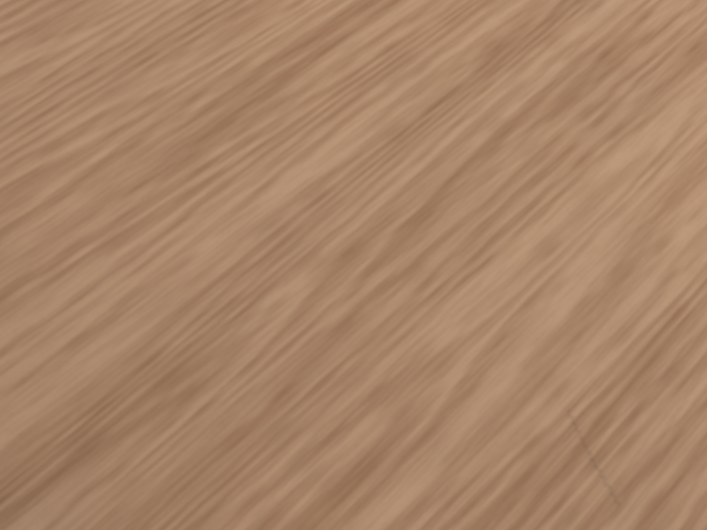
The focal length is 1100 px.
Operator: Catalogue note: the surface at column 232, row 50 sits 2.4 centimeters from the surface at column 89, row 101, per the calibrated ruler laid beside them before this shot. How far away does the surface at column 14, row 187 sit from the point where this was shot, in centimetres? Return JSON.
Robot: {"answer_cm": 16.4}
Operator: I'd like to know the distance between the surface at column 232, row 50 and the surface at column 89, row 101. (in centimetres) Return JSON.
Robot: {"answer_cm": 2.4}
